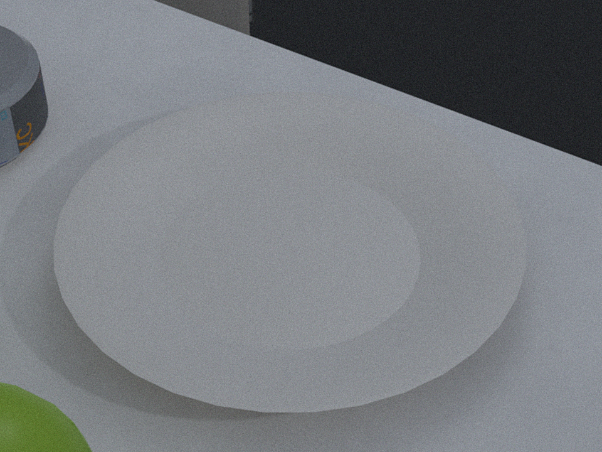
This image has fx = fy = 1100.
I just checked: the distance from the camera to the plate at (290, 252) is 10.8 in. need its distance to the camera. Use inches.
10.8 in
